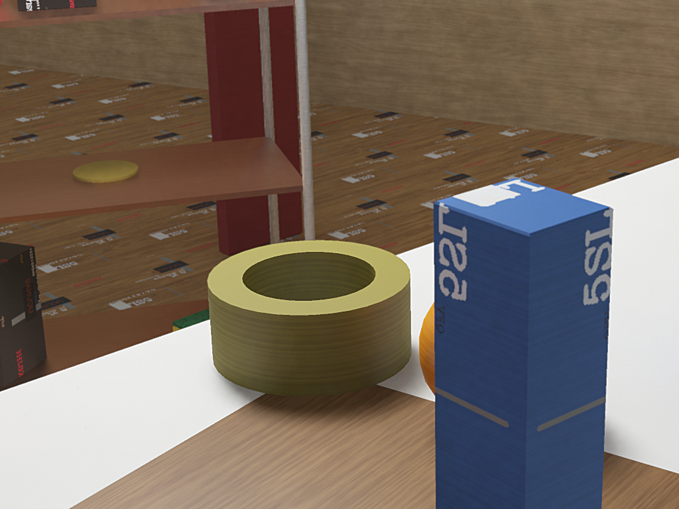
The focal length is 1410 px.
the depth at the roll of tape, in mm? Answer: 752
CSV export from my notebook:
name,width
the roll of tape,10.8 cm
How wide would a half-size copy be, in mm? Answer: 54
